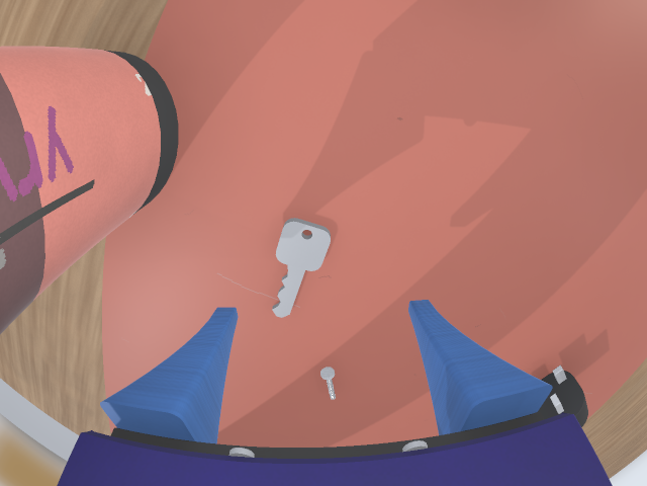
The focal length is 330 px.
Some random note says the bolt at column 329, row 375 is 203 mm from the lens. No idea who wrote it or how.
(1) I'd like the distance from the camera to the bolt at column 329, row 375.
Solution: The distance from the camera to the bolt at column 329, row 375 is 153 mm.
